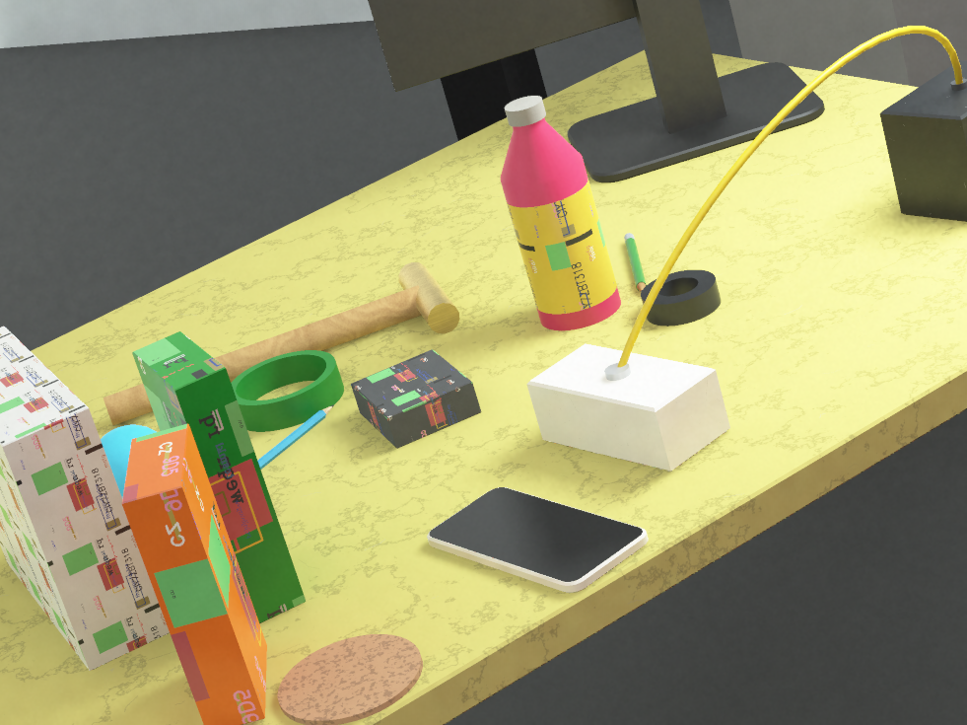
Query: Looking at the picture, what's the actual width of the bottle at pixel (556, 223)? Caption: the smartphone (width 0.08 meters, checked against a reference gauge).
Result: ~0.07 meters
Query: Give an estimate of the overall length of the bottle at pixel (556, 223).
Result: ~0.19 meters
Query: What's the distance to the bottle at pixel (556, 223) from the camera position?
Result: ~1.84 meters
